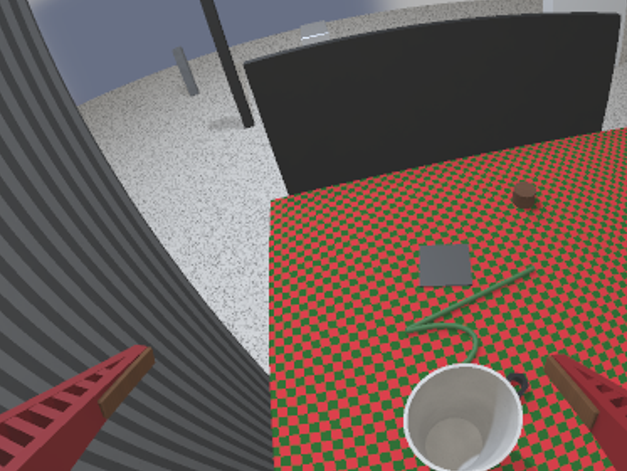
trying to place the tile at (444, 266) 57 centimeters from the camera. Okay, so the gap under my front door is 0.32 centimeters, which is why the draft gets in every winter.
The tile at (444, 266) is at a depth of 46 centimeters.
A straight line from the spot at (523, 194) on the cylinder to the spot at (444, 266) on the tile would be 17 centimeters long.
